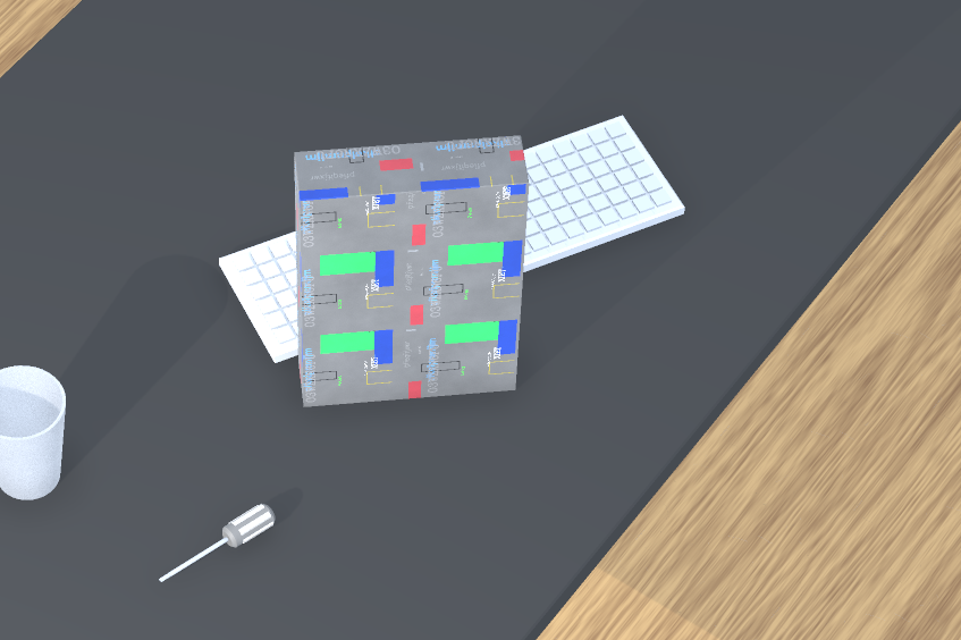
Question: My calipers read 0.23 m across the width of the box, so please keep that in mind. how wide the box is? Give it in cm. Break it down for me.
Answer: Real size = 23.0 cm (your figure)
So the width is 23.0 cm.
